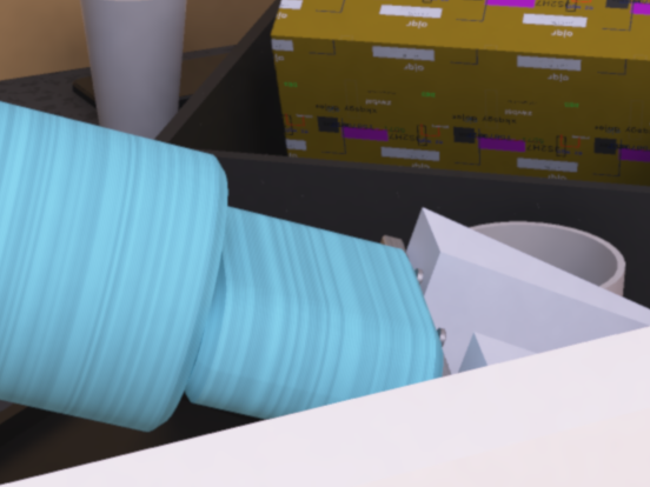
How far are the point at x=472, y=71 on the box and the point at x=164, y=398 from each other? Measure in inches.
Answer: 21.4 inches
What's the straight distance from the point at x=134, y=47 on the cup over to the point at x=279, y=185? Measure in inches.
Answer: 13.4 inches
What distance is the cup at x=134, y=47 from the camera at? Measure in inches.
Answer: 45 inches
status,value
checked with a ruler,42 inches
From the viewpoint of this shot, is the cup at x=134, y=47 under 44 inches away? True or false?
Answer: true
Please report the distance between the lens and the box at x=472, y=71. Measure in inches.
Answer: 34 inches
